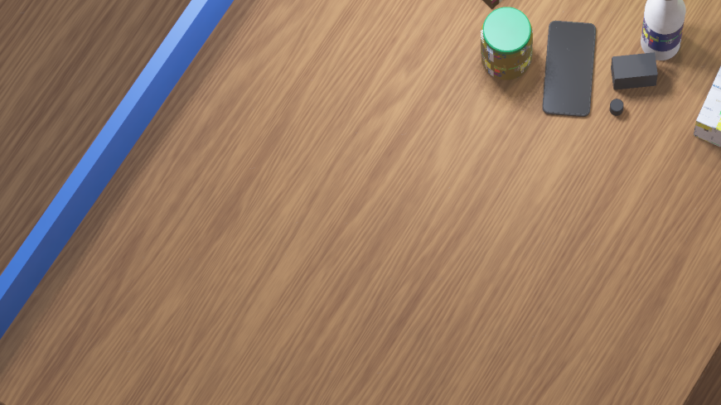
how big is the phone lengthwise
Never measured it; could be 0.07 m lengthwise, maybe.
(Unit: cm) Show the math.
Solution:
Distance from the camera ≈ 458.3 cm
Opposite edges: (565, 115), (572, 22)
Size in pixels = √((572 − 565)² + (115 − 22)²) = 93 px
Focal length ≈ 3050 px
Real size = distance from the camera × size in pixels / focal length = 458.3 × 93 / 3050 = 14.0 cm
